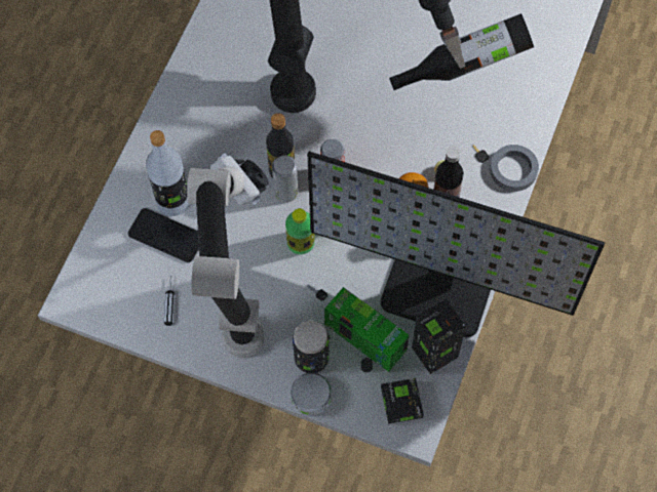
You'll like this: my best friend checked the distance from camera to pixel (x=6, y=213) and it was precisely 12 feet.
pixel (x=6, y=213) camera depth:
12 feet
